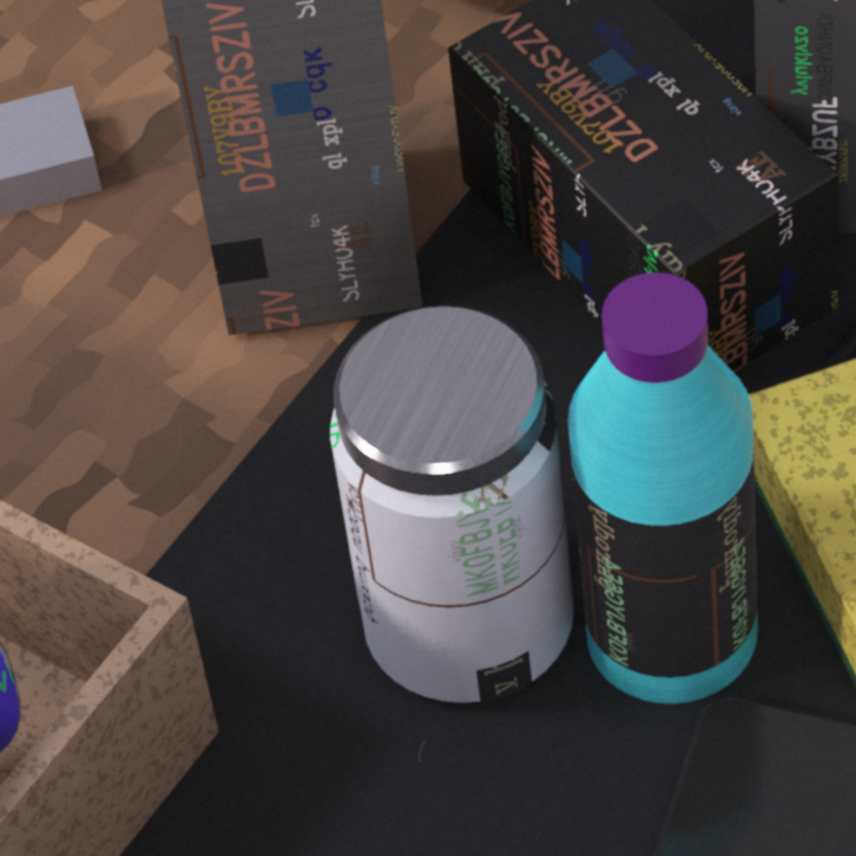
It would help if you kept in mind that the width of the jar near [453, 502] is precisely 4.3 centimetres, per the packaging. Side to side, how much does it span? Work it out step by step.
Real size ≈ 4.3 cm (from the question)
There's nothing to calculate: the width is 4.3 cm.
